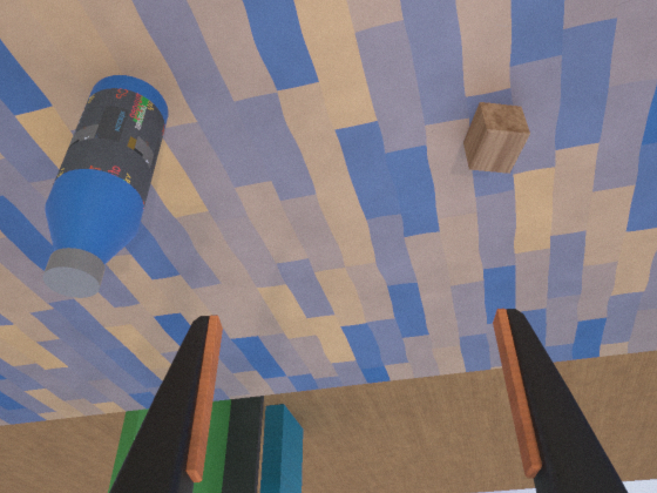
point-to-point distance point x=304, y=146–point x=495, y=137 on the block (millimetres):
142
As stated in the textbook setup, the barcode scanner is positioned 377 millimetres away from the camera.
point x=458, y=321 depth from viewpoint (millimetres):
654
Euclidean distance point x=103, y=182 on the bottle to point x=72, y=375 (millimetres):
502
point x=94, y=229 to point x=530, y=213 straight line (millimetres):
359
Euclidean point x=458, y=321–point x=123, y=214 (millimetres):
420
